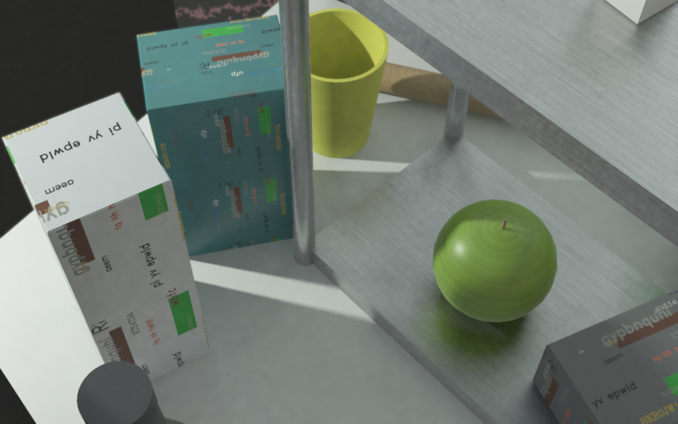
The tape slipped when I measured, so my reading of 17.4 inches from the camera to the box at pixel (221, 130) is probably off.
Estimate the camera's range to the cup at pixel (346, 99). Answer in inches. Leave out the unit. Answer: 26.6
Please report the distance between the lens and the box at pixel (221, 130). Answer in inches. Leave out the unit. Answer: 23
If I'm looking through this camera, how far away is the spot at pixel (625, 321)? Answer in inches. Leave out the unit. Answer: 22.9
